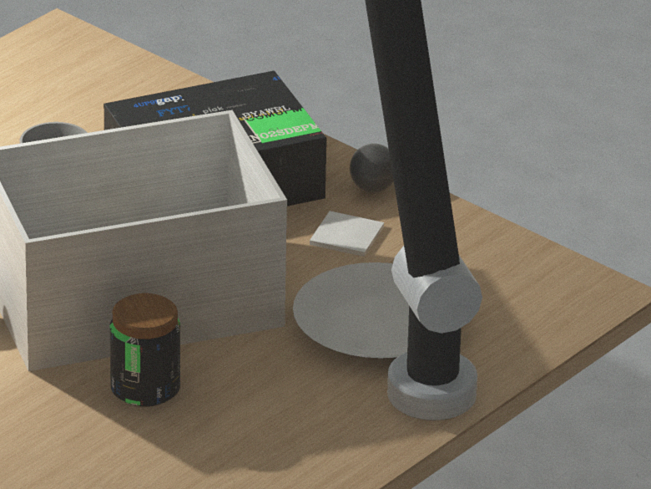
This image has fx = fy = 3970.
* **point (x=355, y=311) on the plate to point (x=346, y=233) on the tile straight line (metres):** 0.16
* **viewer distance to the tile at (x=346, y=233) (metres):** 4.64
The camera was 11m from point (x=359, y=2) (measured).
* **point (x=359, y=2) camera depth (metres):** 11
